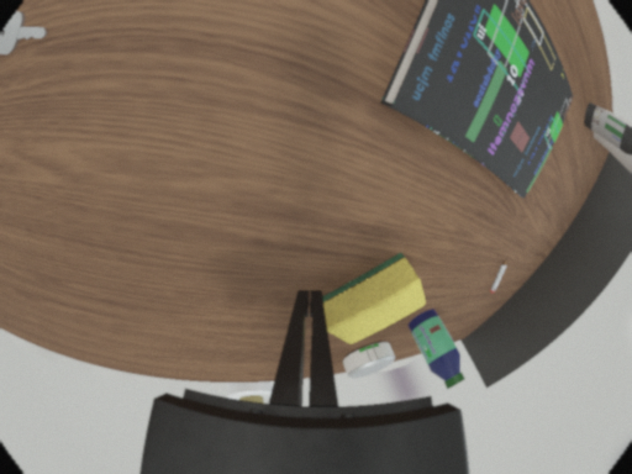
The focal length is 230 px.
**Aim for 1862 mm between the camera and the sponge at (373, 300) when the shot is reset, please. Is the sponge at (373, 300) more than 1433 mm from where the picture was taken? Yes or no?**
no

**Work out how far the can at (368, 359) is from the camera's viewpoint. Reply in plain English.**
Depth: 315 mm.

